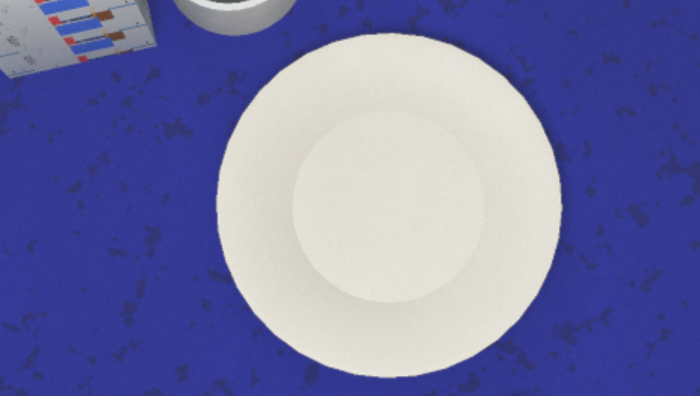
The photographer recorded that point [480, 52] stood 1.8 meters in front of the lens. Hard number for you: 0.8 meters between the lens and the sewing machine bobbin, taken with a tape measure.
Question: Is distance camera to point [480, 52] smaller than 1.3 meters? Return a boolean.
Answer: False

